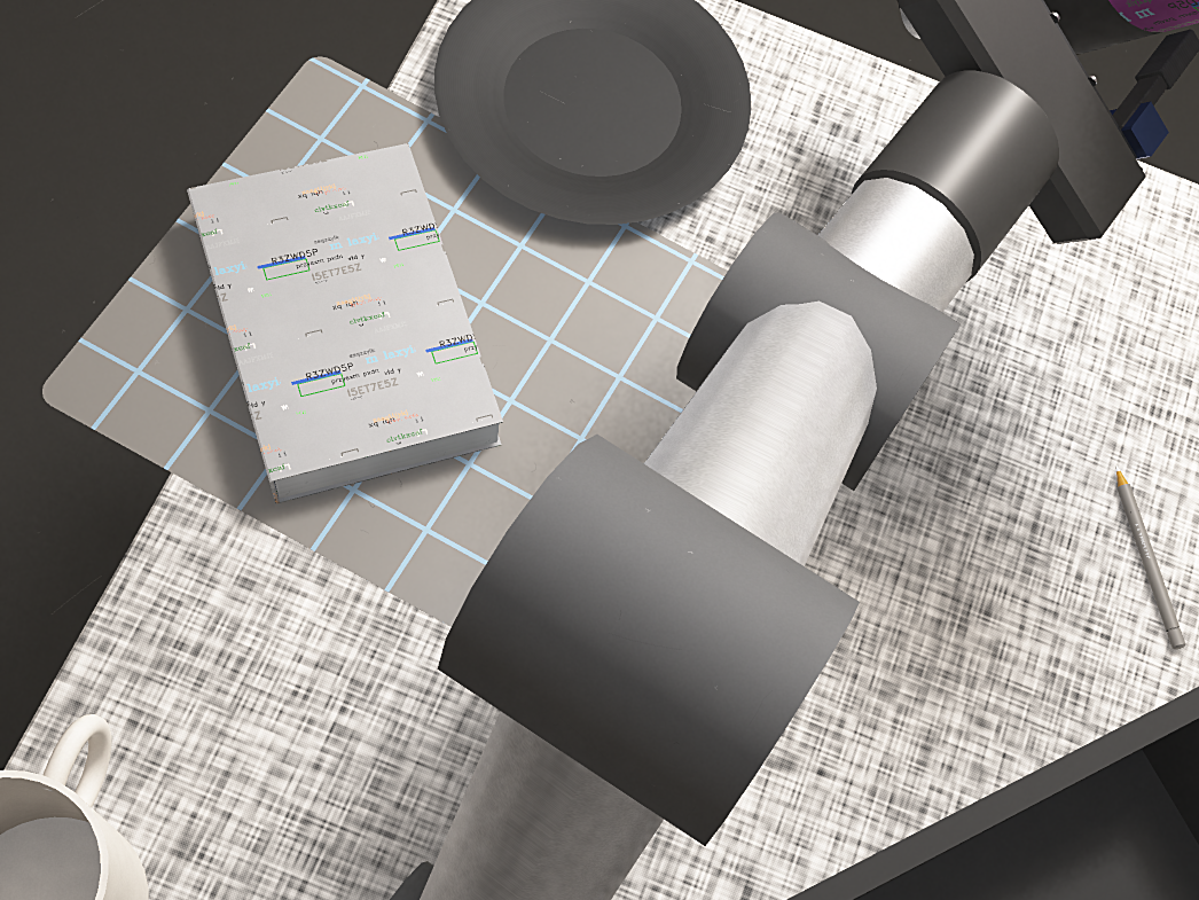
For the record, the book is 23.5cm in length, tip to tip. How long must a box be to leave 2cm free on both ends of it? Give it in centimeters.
It works out to 27.5cm.
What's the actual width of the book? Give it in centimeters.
15.8cm wide.
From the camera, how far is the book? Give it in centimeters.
It's 104.8cm away.
